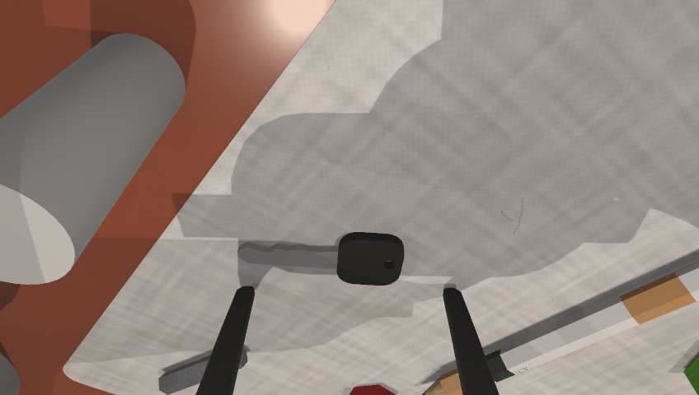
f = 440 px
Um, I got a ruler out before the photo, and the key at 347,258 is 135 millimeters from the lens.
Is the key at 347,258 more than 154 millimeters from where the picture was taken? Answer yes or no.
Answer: No
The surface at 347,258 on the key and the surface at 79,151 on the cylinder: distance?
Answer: About 83 millimeters
